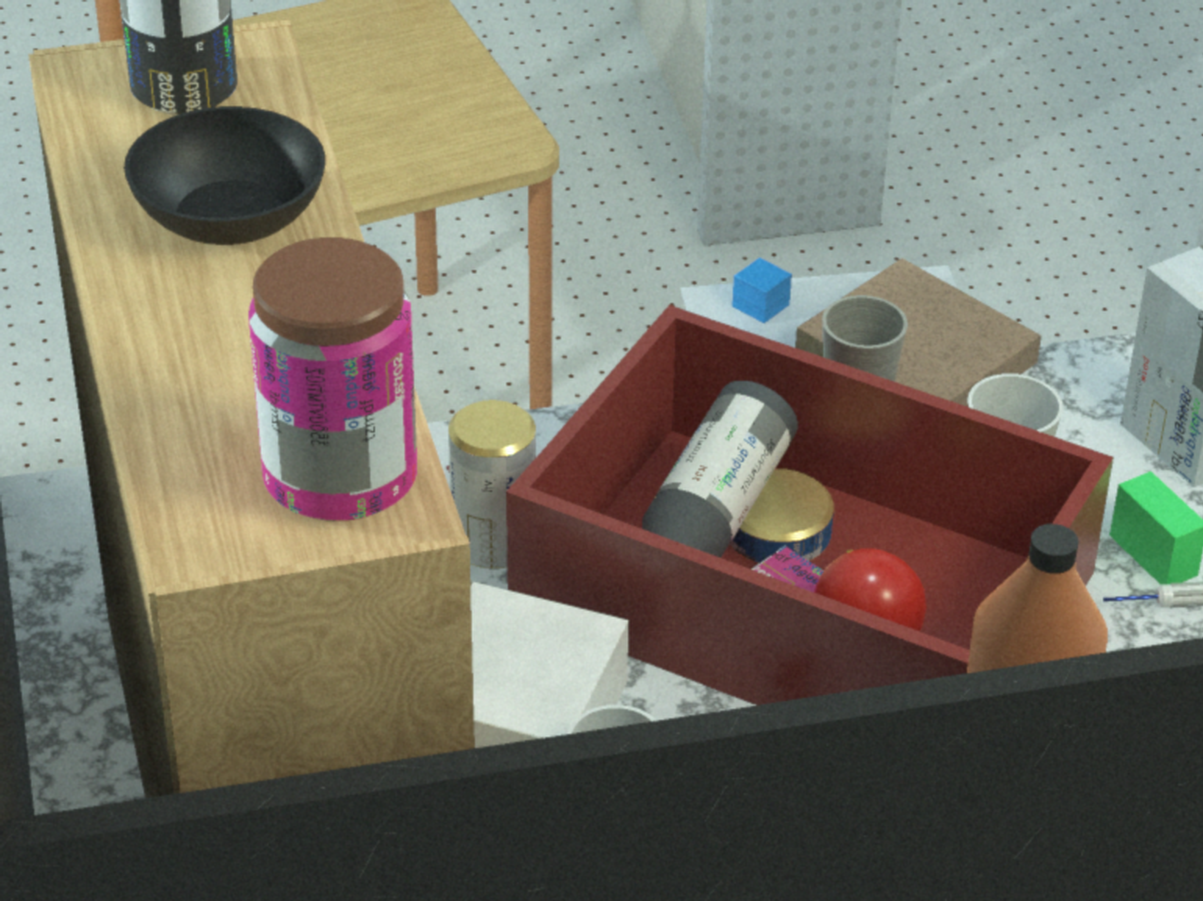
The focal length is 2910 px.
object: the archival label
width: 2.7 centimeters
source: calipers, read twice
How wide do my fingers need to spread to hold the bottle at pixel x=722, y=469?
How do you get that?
Distance ≈ 222.6 cm
Edge pixels: (686, 446), (760, 491)
Apparent size = sqrt((760 - 686)^2 + (491 - 446)^2) = 87 px
Physical size = distance * apparent size / focal length = 222.6 * 87 / 2910 = 6.7 cm
